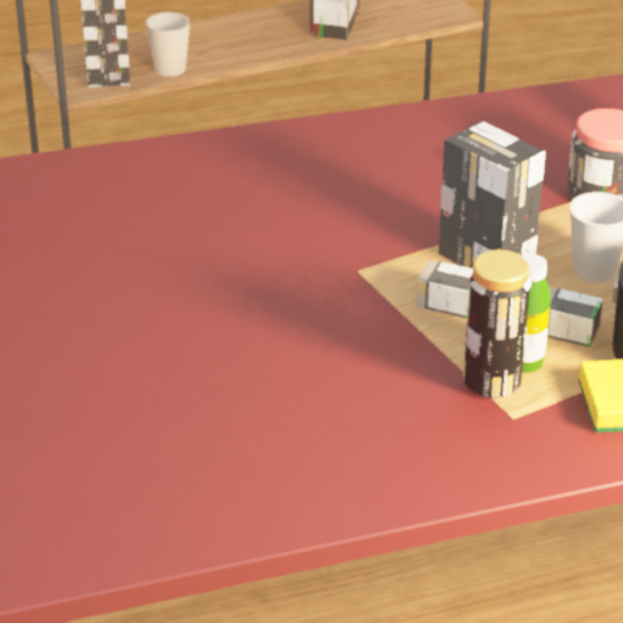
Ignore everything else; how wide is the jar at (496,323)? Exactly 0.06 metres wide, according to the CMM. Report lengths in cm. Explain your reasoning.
True size = 6.0 cm (given)
Answer: 6.0 cm
